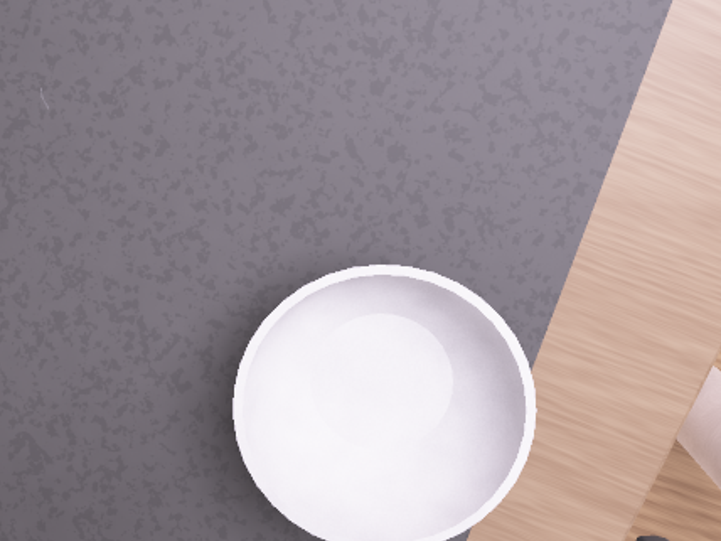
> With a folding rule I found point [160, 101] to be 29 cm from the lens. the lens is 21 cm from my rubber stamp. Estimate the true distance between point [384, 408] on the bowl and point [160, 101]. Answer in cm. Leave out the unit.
12.5
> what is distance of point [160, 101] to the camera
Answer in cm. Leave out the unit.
29
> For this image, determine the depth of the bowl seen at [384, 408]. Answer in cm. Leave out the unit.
30.7
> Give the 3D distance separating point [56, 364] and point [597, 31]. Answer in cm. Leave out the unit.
20.9
